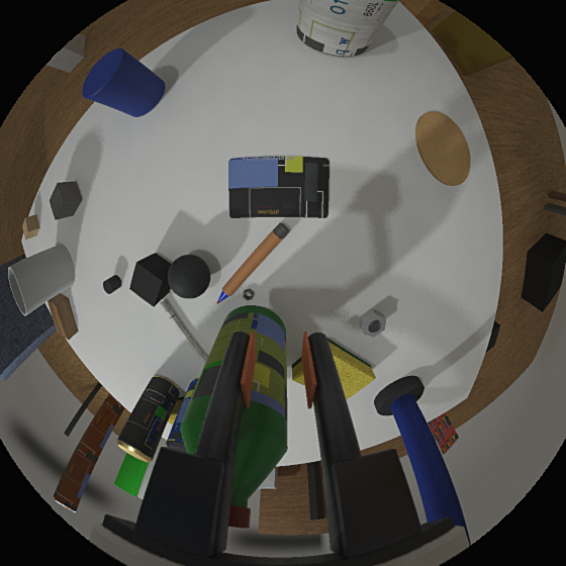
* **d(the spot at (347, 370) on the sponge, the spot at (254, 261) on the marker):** 6.1 inches
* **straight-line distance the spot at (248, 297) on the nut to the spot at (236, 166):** 4.8 inches
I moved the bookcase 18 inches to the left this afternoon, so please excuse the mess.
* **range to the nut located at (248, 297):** 7.6 inches
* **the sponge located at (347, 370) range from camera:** 8 inches
